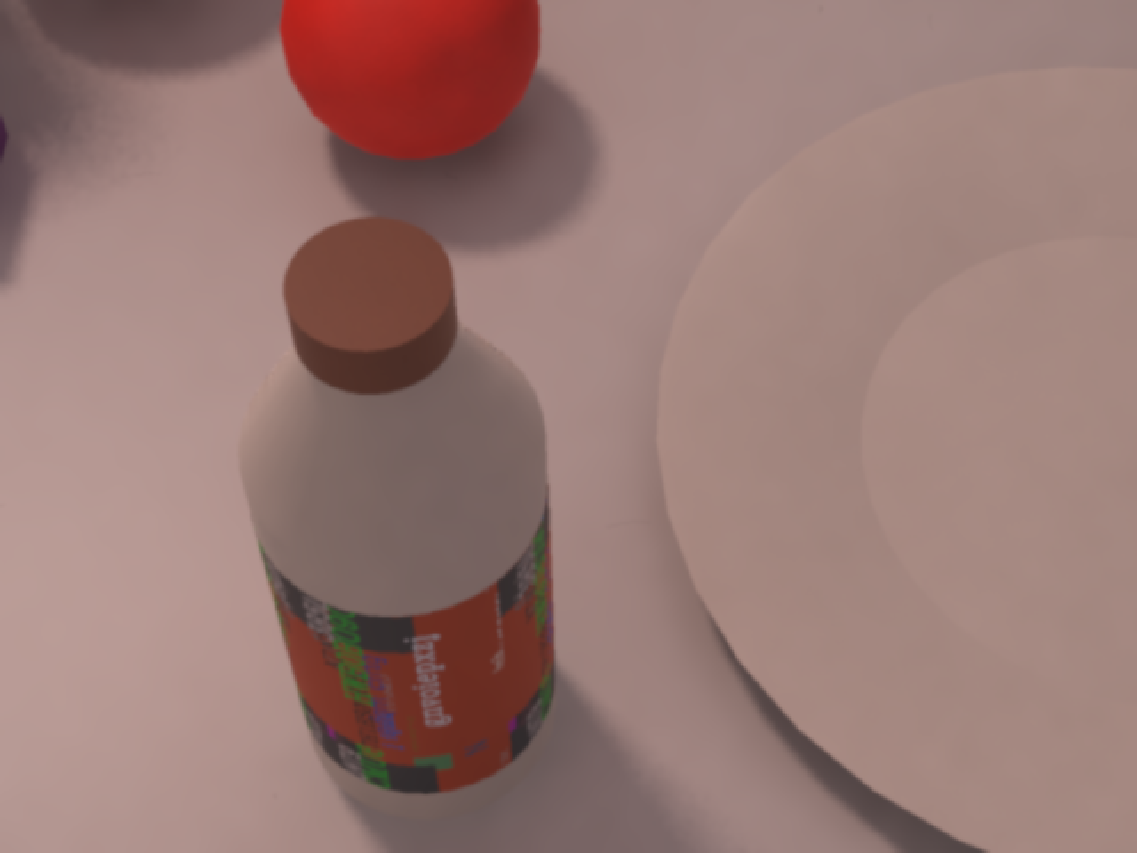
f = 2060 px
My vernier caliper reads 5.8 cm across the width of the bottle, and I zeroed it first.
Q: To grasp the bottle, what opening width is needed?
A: The physical width of the bottle comes out to 5.8 cm.
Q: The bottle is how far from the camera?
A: The camera sees the bottle at a depth of 38.4 cm.
